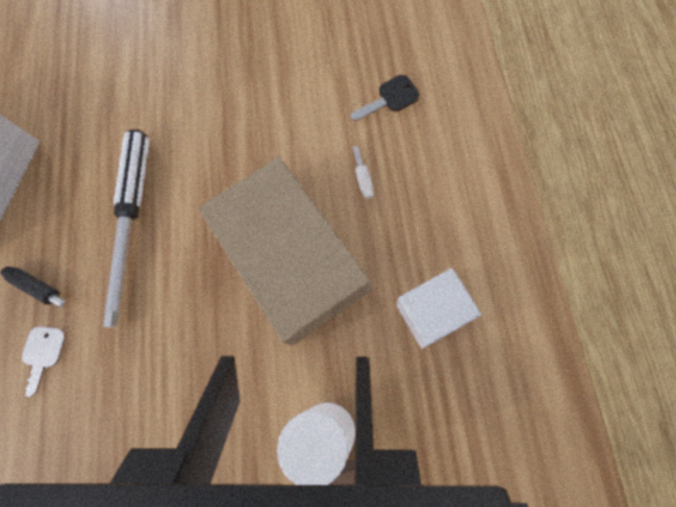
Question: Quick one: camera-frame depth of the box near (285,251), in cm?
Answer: 25.3 centimeters

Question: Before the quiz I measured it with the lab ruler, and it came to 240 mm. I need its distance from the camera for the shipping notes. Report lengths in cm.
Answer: 24 centimeters

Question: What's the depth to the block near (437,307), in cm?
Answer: 22.2 centimeters

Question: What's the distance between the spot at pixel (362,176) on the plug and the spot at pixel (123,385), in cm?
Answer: 19.9 centimeters

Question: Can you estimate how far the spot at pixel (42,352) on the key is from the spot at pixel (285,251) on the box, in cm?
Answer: 16.9 centimeters

